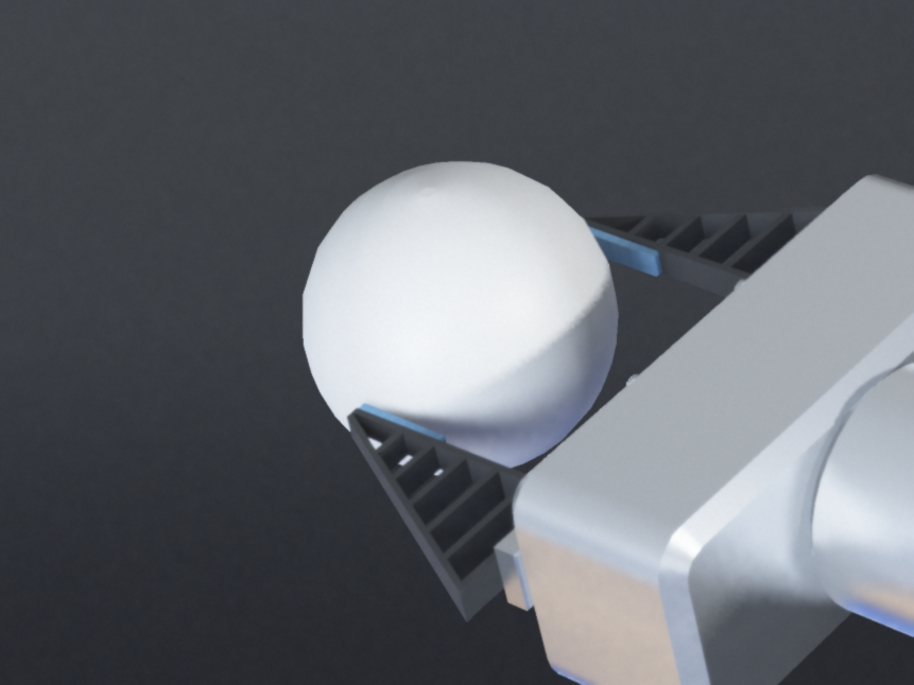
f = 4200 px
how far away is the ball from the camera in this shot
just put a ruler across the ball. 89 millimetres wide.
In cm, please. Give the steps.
Real span = 8.9 cm, as given
Edge pixels: (310, 272), (616, 341)
Apparent span = √((616 − 310)² + (341 − 272)²) = 314 px
Depth = focal length × real span ÷ apparent span = 4200 × 8.9 ÷ 314 = 119.0 cm
